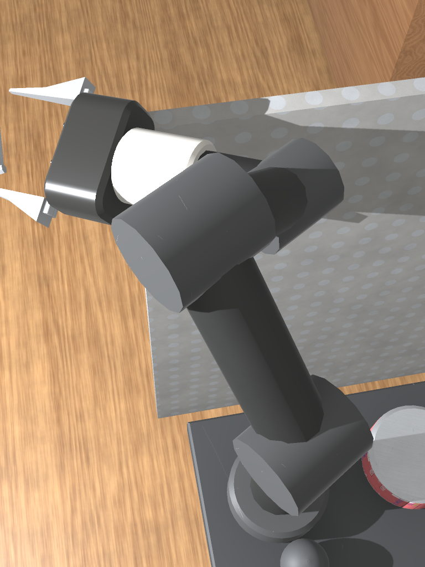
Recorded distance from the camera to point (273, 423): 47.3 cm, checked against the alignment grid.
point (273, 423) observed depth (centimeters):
47.3
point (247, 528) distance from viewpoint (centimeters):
62.7
